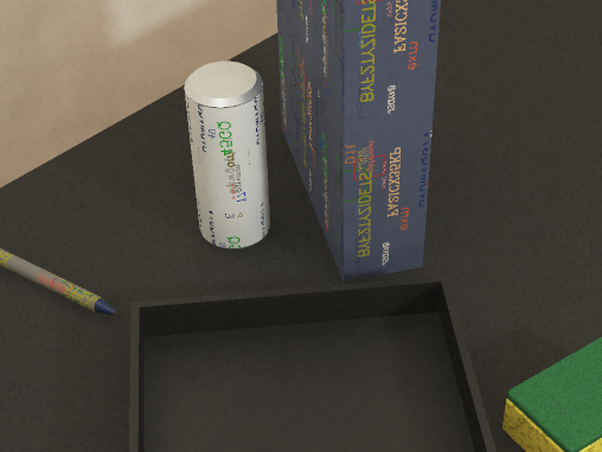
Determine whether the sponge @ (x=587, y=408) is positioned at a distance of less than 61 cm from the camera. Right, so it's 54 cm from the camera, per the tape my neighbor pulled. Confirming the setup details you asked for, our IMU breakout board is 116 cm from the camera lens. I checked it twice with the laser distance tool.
yes
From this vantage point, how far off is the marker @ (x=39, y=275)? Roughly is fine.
65 cm
